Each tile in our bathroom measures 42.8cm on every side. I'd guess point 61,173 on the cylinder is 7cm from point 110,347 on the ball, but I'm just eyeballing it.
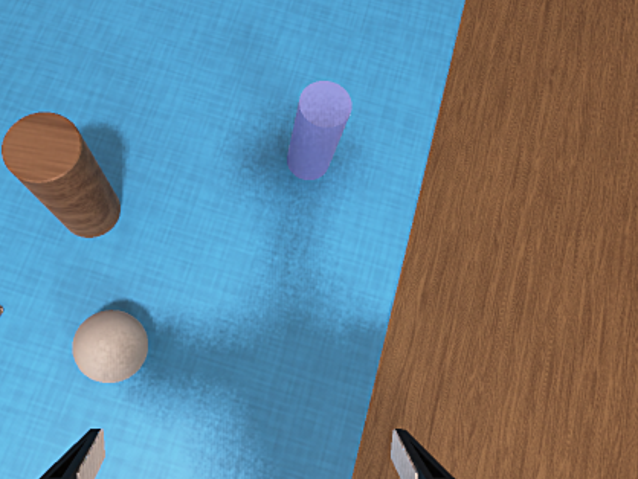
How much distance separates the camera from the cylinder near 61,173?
The cylinder near 61,173 sits 22.6cm from the camera.
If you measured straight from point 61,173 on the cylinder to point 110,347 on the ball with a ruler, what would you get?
The direct distance between point 61,173 on the cylinder and point 110,347 on the ball works out to 9.5cm.
